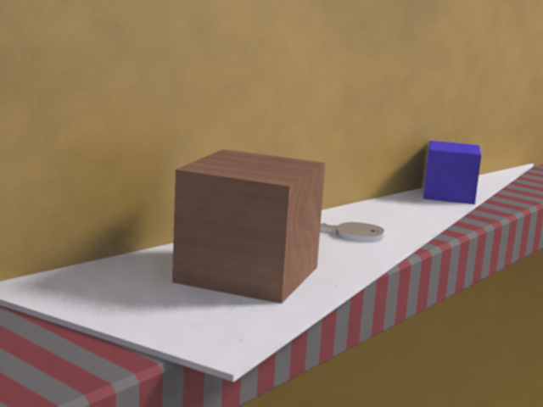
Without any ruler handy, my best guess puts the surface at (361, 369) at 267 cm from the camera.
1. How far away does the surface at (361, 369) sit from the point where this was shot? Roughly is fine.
About 230 cm.
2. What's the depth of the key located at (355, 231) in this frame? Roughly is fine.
About 36 cm.
